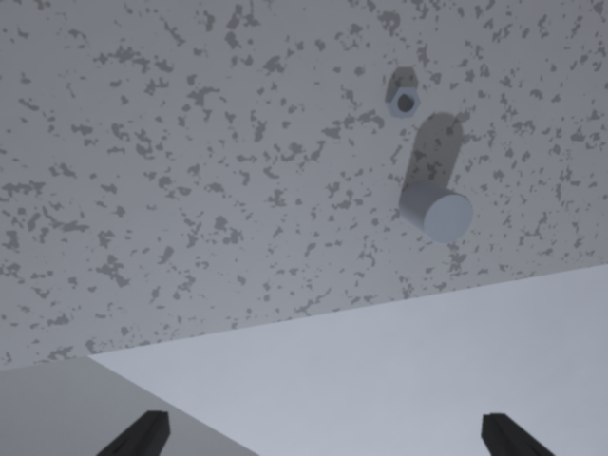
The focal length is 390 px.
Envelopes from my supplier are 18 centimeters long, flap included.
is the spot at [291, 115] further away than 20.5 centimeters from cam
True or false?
False.
